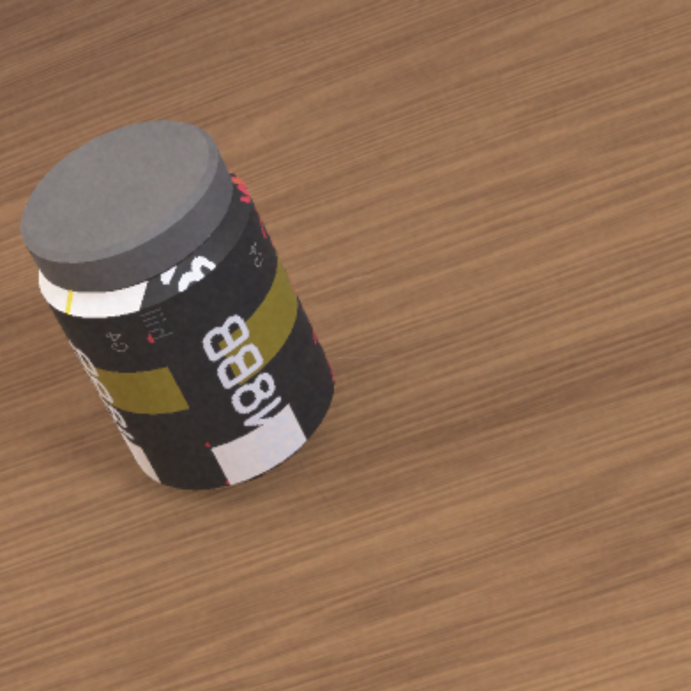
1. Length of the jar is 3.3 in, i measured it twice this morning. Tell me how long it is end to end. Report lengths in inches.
3.3 in
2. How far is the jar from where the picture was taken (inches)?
18.7 in
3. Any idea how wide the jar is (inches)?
1.9 in
